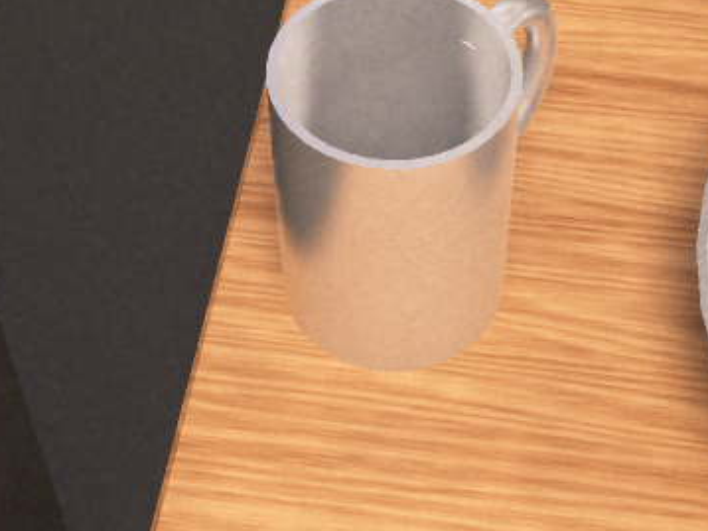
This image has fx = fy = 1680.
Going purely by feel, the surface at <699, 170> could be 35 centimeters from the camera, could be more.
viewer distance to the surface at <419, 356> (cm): 48
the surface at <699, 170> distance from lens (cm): 53
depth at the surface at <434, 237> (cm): 44
